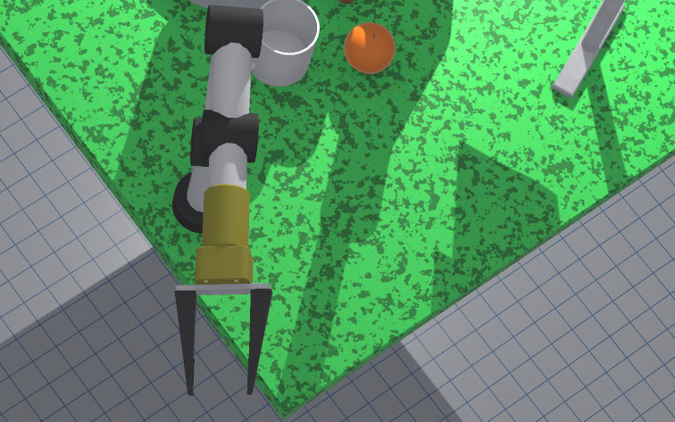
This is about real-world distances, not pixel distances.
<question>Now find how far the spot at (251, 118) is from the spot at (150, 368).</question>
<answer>Looks like 1.26 m.</answer>
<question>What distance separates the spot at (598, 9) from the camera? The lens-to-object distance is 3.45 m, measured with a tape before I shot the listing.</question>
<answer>3.45 m.</answer>
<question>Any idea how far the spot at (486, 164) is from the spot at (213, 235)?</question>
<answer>I get 0.58 m.</answer>
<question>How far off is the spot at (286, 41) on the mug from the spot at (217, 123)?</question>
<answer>It comes to 0.46 m.</answer>
